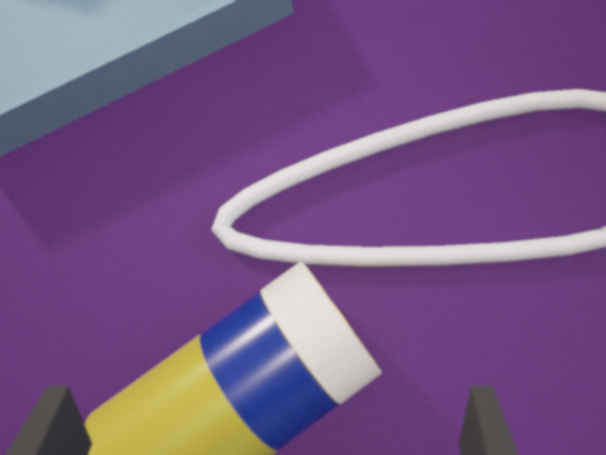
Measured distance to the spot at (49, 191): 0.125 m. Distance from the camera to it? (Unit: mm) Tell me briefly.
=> The camera is 125 millimeters from the spot at (49, 191).
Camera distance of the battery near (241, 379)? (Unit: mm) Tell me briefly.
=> 91 millimeters from the camera.
